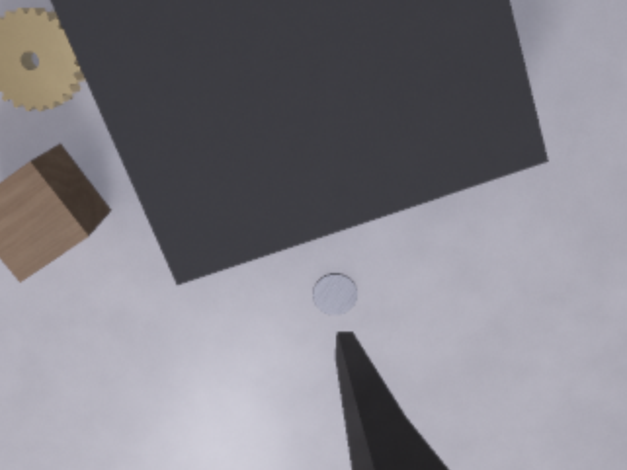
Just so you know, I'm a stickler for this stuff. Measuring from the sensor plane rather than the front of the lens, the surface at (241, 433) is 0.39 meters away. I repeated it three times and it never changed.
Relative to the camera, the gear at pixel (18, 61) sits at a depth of 0.301 meters.
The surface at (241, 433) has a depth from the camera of 0.39 meters.
